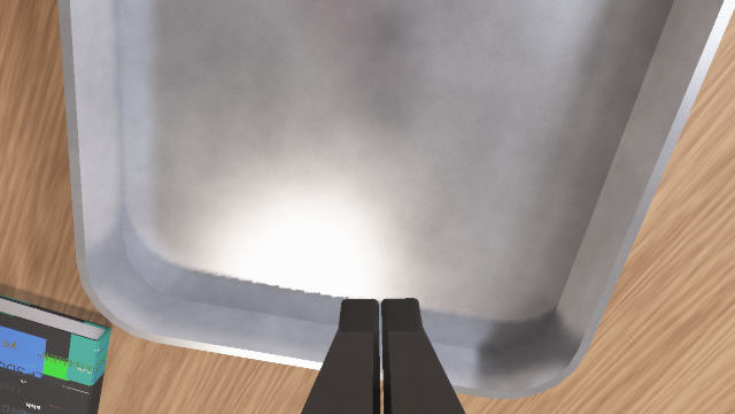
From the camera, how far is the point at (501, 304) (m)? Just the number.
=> 0.288
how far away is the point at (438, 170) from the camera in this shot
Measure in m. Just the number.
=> 0.259
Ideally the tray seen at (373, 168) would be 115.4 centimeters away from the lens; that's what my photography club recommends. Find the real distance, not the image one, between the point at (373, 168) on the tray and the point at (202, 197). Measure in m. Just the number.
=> 0.104
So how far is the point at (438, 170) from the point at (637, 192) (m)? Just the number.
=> 0.101
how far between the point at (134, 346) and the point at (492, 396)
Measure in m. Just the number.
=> 0.241
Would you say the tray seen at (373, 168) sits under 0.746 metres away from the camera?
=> yes
